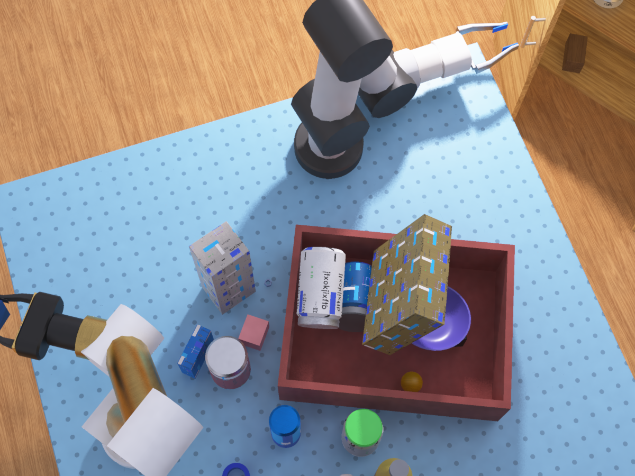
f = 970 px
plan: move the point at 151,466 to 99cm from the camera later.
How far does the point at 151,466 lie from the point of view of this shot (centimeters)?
135
